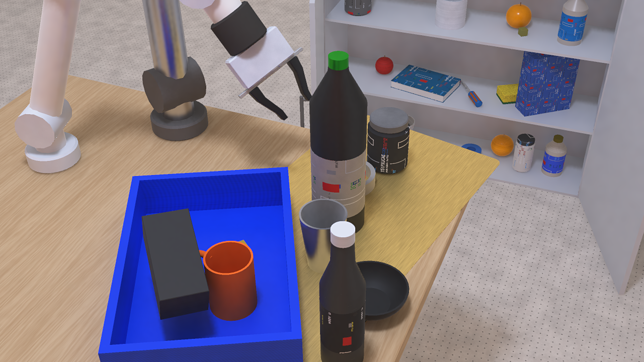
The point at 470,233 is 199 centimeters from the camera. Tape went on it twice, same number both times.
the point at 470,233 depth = 199 centimeters
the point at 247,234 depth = 108 centimeters
